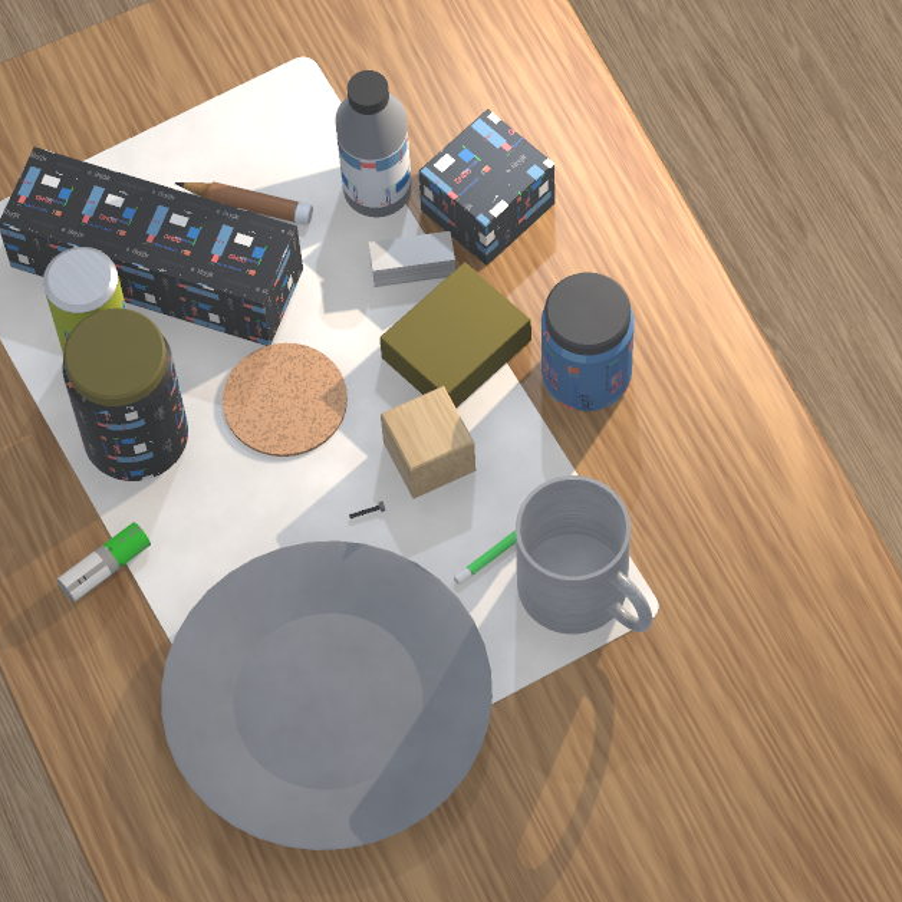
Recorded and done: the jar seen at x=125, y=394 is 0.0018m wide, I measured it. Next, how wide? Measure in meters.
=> Roughly 0.08m. The 0.0018m figure must have the wrong number or unit.
